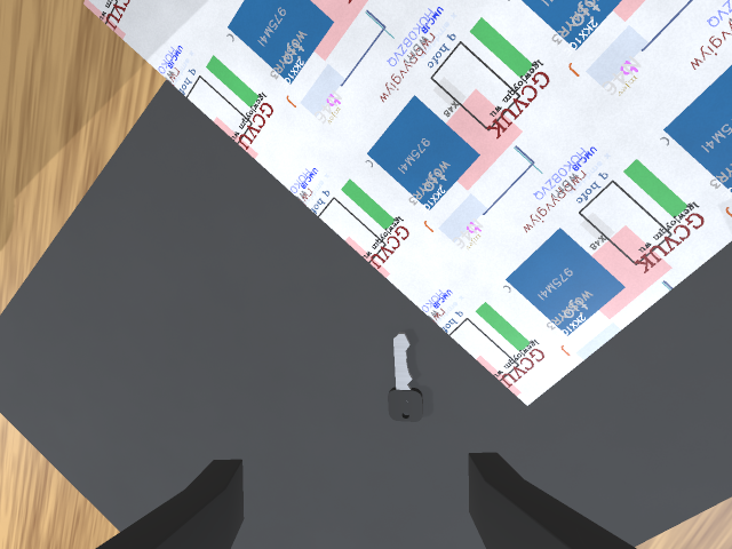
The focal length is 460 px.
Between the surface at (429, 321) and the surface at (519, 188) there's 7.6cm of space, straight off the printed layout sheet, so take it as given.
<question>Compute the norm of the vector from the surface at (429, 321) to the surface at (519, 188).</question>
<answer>7.6cm</answer>
